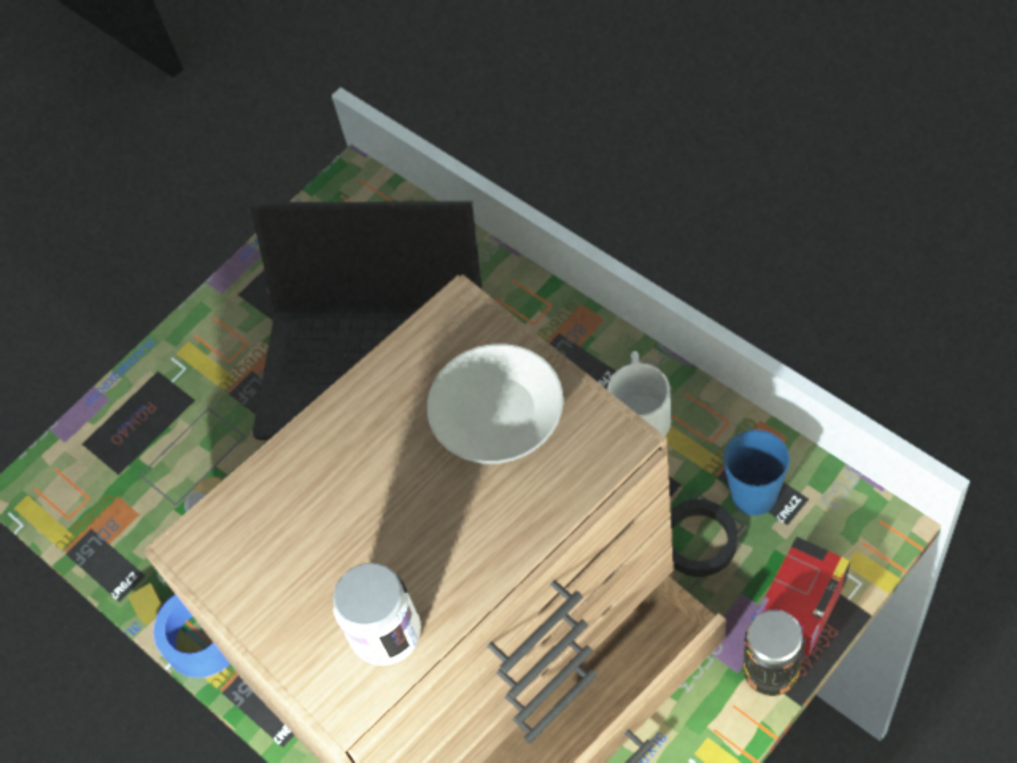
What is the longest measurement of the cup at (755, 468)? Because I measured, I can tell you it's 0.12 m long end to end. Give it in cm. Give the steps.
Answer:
True size ~ 12.0 cm (as stated)
No estimate is needed, so the answer is 12.0 cm.
